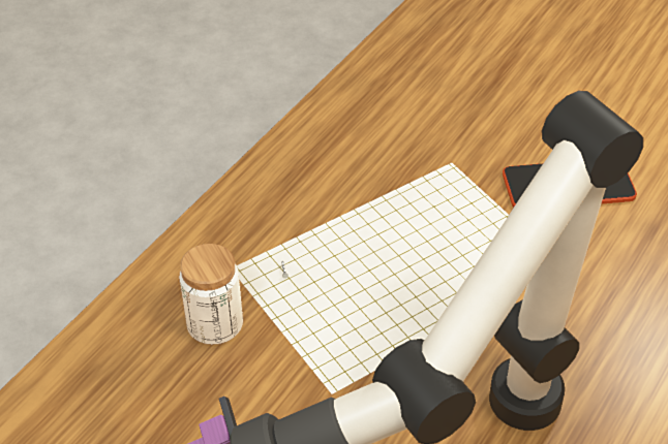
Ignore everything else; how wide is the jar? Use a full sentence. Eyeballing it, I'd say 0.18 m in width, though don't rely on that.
Measured across, the jar comes to 0.06 m.
